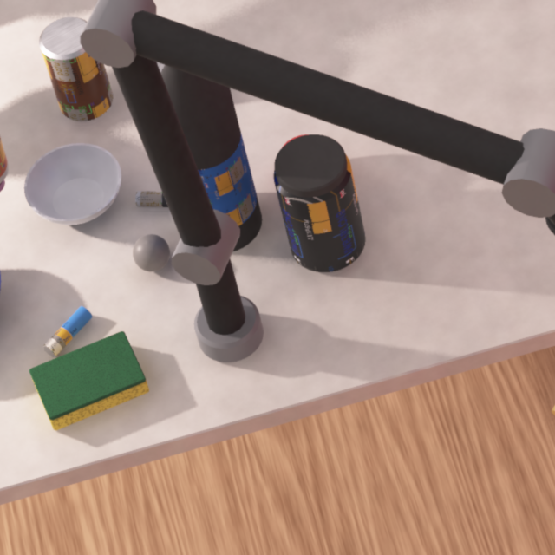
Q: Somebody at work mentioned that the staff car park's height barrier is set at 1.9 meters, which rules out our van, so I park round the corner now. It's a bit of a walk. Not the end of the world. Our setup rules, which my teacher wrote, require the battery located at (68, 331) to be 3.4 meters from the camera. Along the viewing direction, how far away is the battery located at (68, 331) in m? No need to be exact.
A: 3.1
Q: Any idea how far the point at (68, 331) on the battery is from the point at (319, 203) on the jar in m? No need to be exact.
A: 0.3
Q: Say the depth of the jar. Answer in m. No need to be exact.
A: 3
